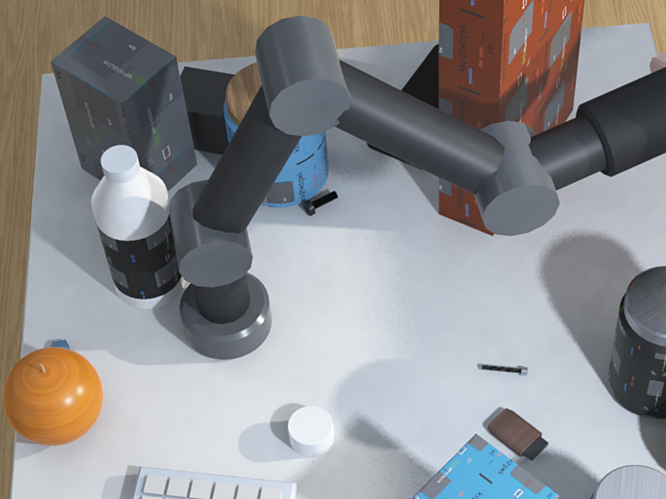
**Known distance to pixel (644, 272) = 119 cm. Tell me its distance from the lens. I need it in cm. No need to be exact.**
The depth is 119 cm.

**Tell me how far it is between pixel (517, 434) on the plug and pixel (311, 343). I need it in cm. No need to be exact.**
I get 20 cm.

